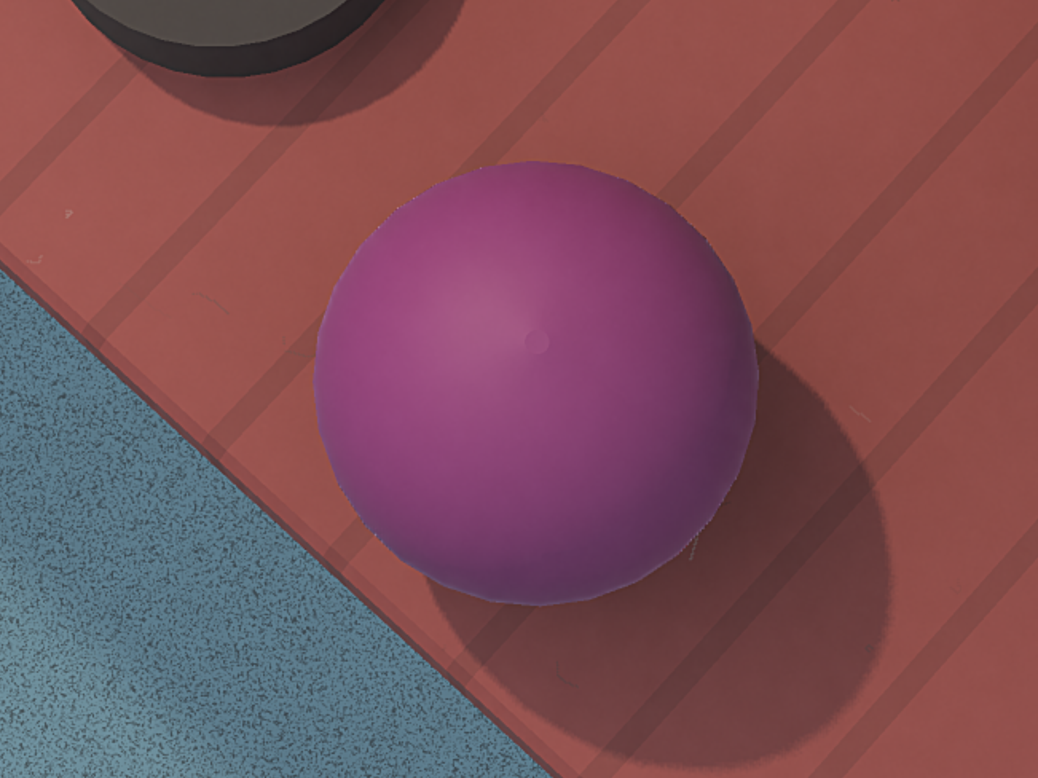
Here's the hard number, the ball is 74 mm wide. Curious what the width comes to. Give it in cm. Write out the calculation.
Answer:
Real size = 7.4 cm (as stated)
No estimate is needed, so the answer is 7.4 cm.
